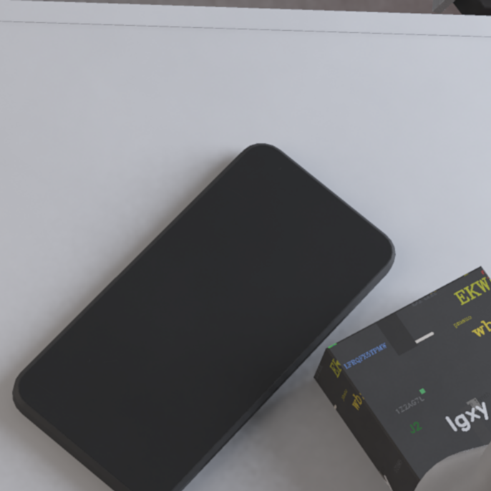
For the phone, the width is 0.08m.
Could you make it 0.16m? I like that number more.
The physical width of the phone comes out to 0.08m.
